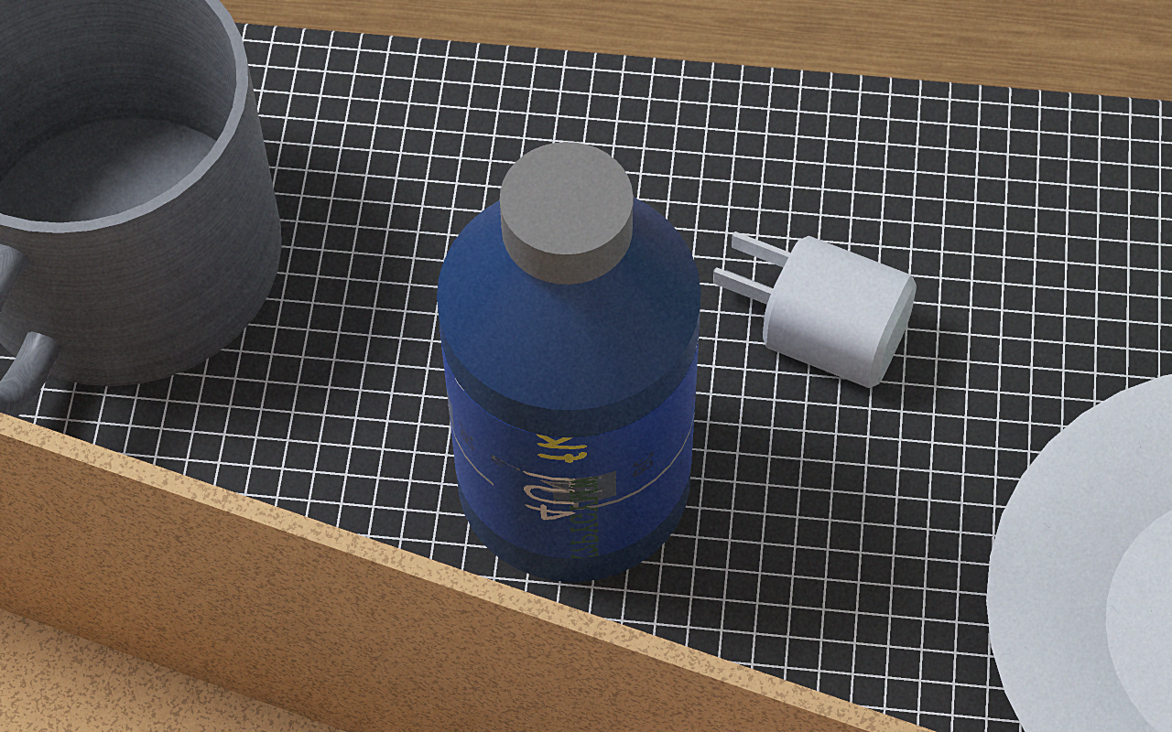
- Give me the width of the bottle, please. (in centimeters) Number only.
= 6.1
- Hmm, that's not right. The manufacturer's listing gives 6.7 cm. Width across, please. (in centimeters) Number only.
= 6.7
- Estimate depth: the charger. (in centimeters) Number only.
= 78.6
